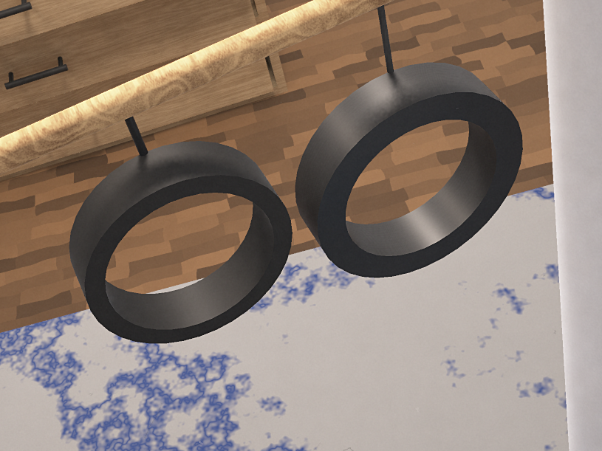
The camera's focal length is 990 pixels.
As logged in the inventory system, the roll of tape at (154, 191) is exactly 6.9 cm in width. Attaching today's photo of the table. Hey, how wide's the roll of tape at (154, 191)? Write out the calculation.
True span ≈ 6.9 cm (given)
So the width is 6.9 cm.
